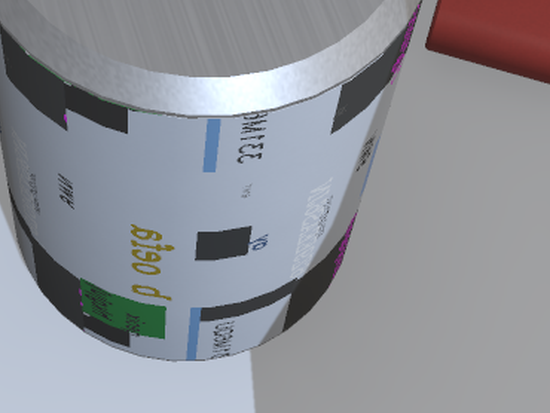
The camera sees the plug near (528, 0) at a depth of 13 in.
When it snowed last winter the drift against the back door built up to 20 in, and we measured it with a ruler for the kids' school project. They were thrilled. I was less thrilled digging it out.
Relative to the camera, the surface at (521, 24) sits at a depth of 13 in.
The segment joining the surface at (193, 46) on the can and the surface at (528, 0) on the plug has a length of 6 in.
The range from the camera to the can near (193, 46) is 8 in.
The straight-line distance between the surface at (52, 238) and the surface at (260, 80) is 3 in.
